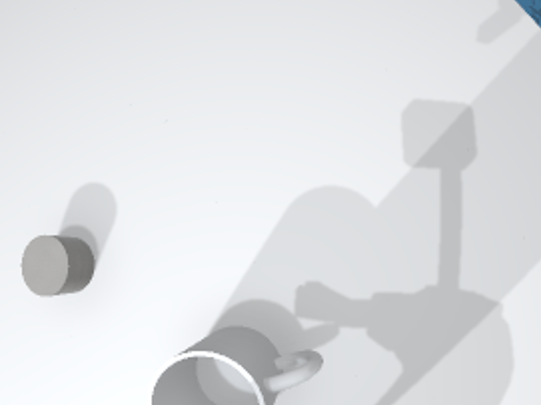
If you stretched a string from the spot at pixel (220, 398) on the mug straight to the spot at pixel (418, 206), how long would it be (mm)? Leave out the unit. 225
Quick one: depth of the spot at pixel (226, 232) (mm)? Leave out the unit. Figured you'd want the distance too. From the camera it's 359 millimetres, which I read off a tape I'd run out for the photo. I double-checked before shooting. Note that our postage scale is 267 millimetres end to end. 359
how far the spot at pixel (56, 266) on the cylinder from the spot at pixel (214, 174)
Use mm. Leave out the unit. 149
